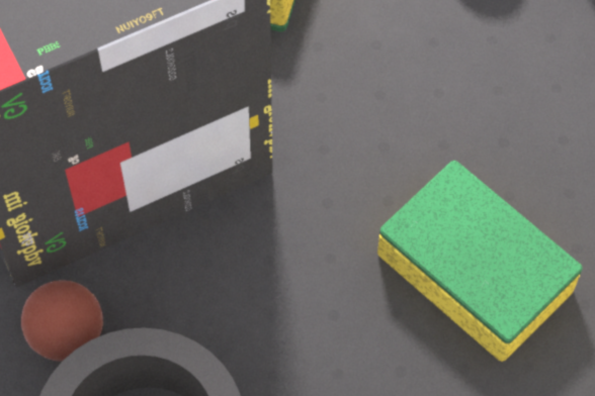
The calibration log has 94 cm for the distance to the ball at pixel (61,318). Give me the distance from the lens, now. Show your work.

Depth ≈ 94.0 cm (given)
Answer: 94.0 cm
